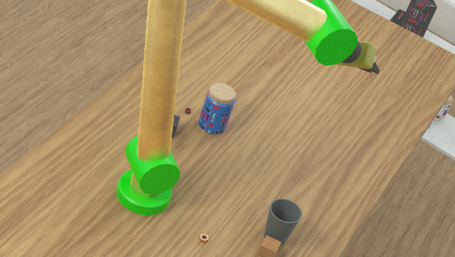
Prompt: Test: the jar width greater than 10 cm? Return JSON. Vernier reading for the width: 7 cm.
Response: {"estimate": false}

